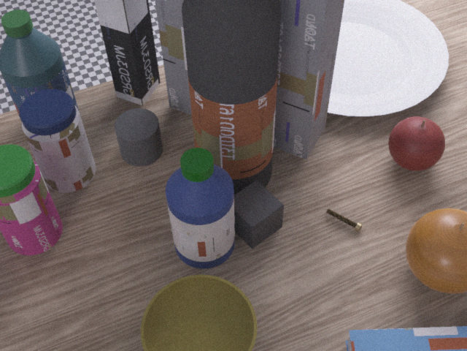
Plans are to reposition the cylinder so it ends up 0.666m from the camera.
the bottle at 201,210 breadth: 0.062m
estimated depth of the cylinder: 0.7m
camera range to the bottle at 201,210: 0.57m
